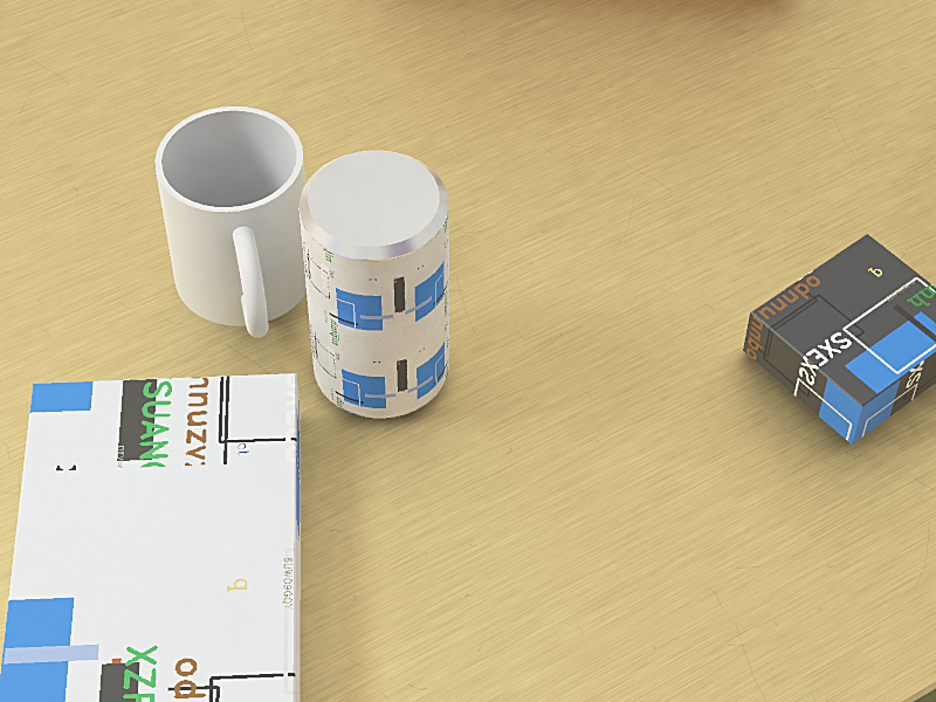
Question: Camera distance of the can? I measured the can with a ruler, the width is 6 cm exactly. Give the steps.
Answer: Real span = 6.0 cm, as given
Endpoints: (305, 284), (448, 284)
Span in the image = 448 - 305 = 143 px
Focal length ~ 1920 px
Distance = focal length * real span / span in the image = 1920 * 6.0 / 143 = 80.6 cm
